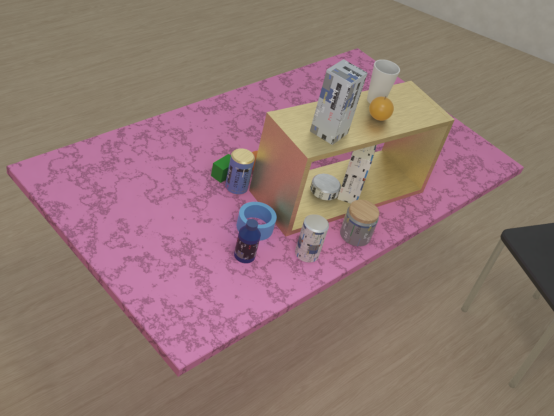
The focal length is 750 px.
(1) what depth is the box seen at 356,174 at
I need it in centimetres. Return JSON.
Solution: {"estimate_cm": 210}
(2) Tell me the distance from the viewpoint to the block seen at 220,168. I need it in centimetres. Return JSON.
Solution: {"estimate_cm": 212}
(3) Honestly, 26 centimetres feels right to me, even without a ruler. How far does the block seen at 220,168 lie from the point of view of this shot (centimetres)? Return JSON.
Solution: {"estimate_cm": 212}
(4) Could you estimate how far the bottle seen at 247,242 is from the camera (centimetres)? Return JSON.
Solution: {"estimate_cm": 189}
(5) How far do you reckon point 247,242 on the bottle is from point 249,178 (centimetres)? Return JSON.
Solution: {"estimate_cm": 27}
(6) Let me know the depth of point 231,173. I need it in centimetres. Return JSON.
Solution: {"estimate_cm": 208}
